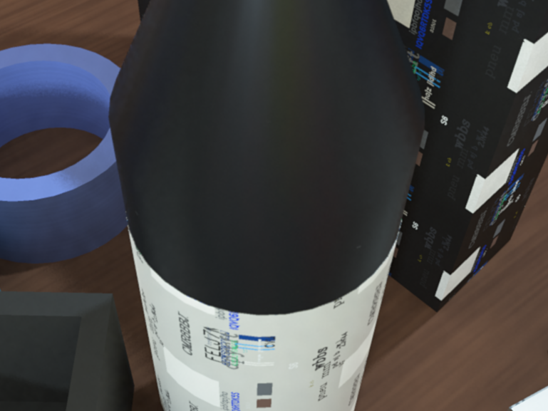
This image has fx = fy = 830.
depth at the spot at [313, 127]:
16.7 cm
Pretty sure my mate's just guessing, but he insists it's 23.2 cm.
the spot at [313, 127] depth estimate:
16.7 cm
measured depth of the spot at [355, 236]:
18.9 cm
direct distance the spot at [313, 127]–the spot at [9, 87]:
28.8 cm
